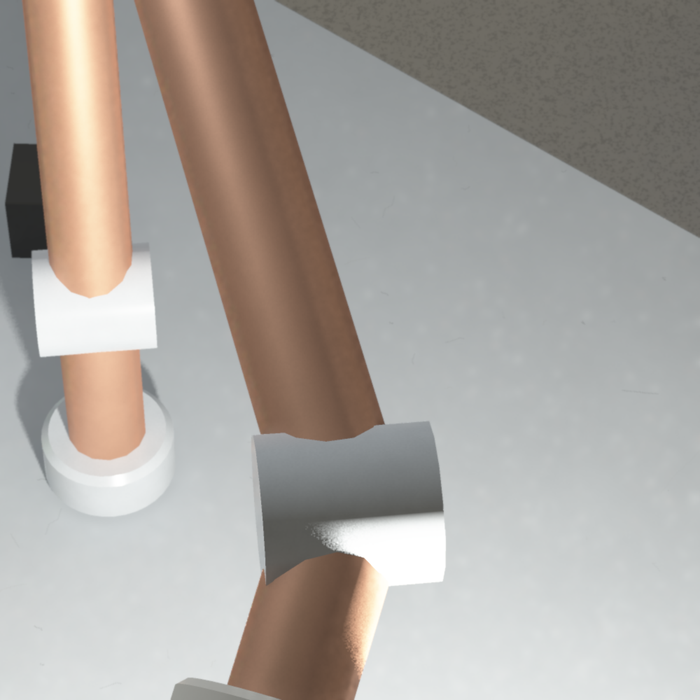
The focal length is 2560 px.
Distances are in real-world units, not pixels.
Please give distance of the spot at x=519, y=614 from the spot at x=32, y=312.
0.34 m.

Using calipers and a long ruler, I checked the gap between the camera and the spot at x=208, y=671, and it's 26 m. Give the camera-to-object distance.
It looks closer to 1.33 m, so I'd double-check that 26 m.

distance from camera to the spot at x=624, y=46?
2.91 m.

